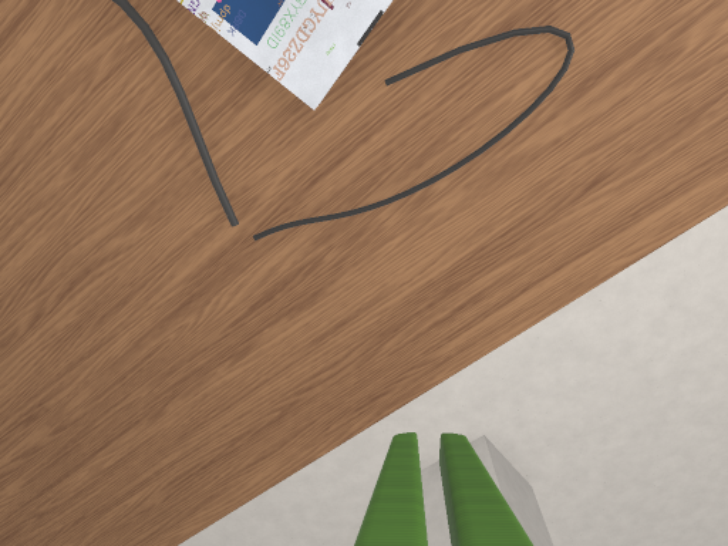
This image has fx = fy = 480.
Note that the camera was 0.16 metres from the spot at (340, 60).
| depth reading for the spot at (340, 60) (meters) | 0.16 |
